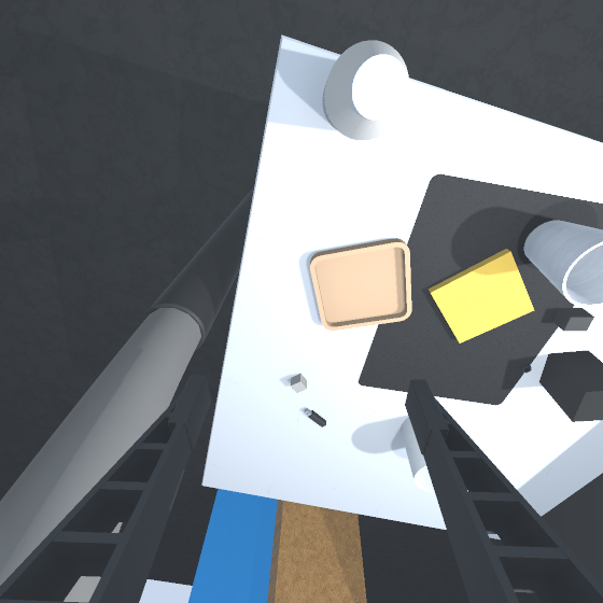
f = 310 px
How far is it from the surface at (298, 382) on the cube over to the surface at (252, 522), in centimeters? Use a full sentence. The surface at (298, 382) on the cube and the surface at (252, 522) are 206.3 cm apart.
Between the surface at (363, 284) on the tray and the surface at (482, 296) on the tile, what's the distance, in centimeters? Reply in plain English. Straight-line distance, the surface at (363, 284) on the tray to the surface at (482, 296) on the tile: 15.8 cm.
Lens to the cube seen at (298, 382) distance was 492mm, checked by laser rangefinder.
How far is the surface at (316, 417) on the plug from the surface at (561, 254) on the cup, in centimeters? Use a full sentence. In the real scene, the surface at (316, 417) on the plug and the surface at (561, 254) on the cup are separated by 41.9 cm, point to point.
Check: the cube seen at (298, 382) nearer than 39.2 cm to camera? No.
